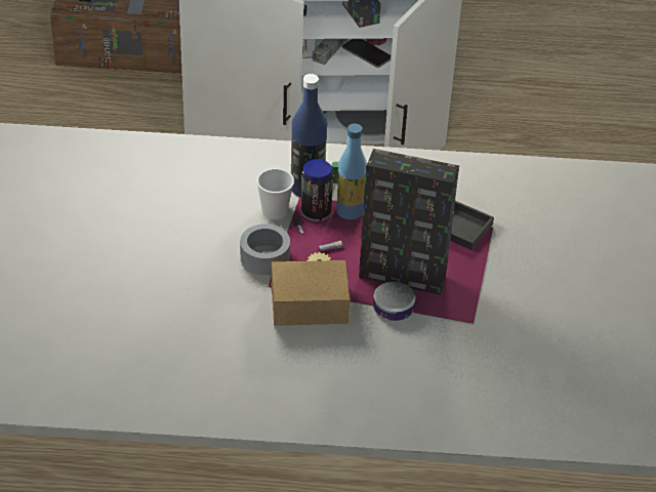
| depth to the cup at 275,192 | 3.23 m. |
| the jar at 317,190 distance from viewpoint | 3.23 m. |
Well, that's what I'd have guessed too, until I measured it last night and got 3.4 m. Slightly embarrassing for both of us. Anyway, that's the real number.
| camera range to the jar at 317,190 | 3.4 m. |
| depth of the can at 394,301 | 3.25 m. |
